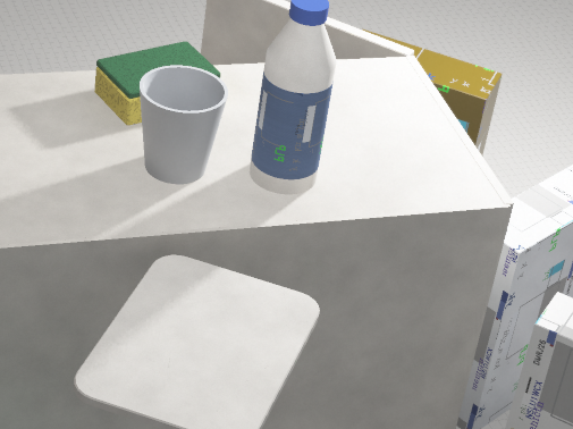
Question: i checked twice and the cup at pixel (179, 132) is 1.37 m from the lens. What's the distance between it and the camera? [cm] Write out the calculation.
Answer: Depth = 137.0 cm (your figure)
No estimate is needed, so the answer is 137.0 cm.
